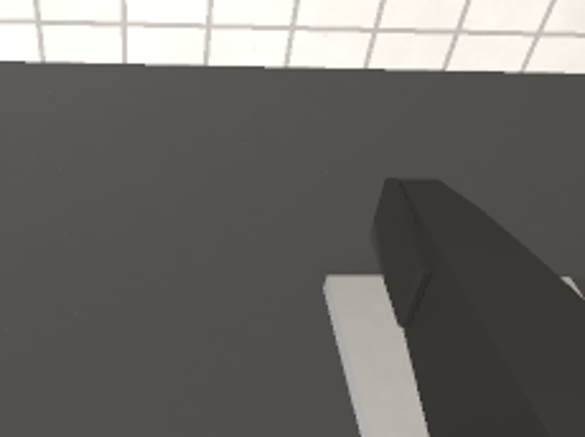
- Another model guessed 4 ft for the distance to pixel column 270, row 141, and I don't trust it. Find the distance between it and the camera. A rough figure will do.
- 5 ft.
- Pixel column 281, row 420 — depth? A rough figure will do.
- 8 ft.
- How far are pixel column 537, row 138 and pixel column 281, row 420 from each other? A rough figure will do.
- 5 ft.
